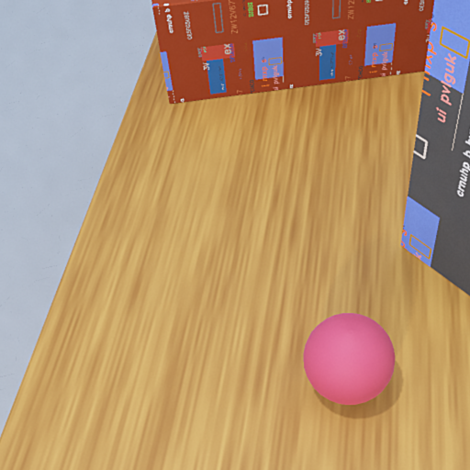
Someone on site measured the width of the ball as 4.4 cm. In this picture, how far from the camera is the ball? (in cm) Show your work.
Real size ≈ 4.4 cm (as stated)
Endpoints: (304, 358), (395, 358)
Size in pixels = 395 - 304 = 91 px
Focal length ≈ 750 px
Distance from the camera = focal length · real size / size in pixels = 750 · 4.4 / 91 = 36.3 cm
